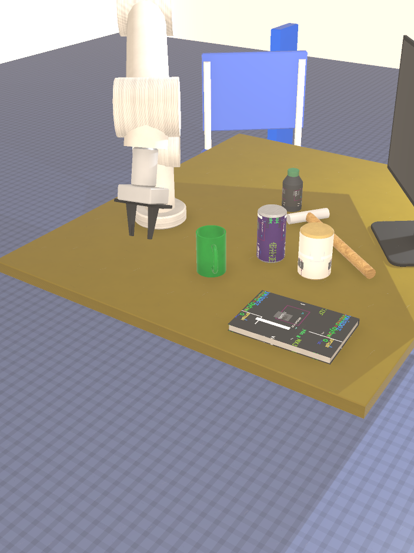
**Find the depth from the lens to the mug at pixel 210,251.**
The mug at pixel 210,251 sits 1520 millimeters from the camera.

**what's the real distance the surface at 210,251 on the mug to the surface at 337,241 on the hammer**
Measured point to point, the surface at 210,251 on the mug and the surface at 337,241 on the hammer are 327 millimeters apart.

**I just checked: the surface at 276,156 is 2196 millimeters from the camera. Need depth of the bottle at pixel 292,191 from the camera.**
The bottle at pixel 292,191 sits 1814 millimeters from the camera.

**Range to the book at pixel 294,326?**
The book at pixel 294,326 sits 1357 millimeters from the camera.

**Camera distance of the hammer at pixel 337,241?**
The range from the camera to the hammer at pixel 337,241 is 1645 millimeters.

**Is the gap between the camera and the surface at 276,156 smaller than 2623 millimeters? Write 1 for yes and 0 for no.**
1

